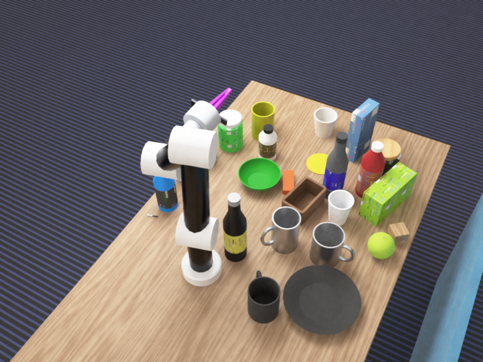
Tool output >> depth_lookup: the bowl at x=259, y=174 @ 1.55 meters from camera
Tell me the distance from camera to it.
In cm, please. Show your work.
Distance from the camera ≈ 155.0 cm, as given
So the depth is 155.0 cm.
